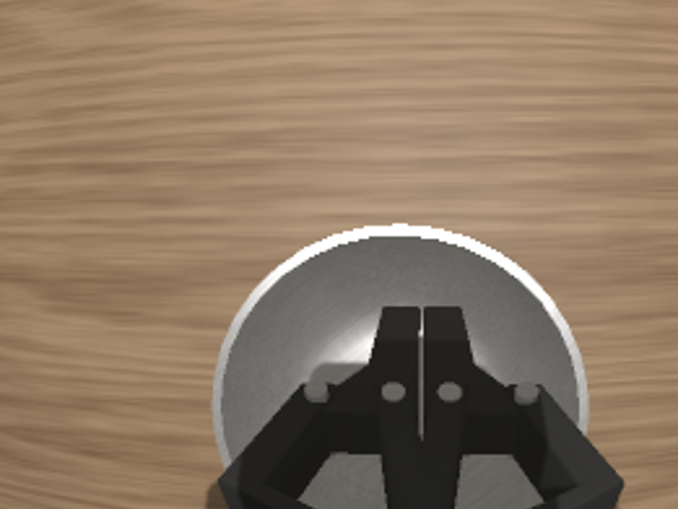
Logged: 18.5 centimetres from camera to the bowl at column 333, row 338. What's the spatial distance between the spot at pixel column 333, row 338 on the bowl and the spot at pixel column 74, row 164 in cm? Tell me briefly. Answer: 11.2 centimetres
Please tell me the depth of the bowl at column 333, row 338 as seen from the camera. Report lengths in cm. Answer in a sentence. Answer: The camera is 18.5 centimetres from the bowl at column 333, row 338.
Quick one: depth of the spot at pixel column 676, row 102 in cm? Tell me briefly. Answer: Depth: 17.6 centimetres.
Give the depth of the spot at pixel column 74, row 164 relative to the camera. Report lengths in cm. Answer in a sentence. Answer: The depth is 20.3 centimetres.
